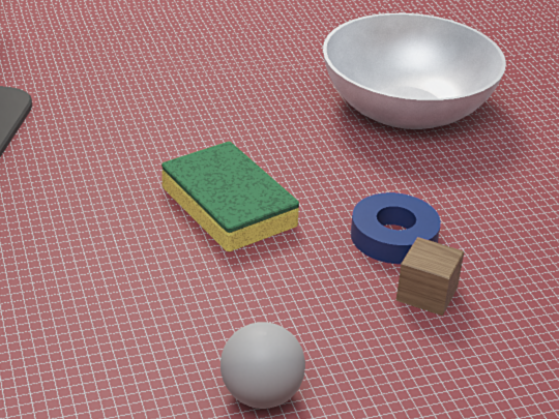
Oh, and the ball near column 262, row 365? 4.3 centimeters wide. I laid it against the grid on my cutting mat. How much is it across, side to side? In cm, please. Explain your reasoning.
Real size ≈ 4.3 cm (from the question)
No estimate is needed, so the answer is 4.3 cm.
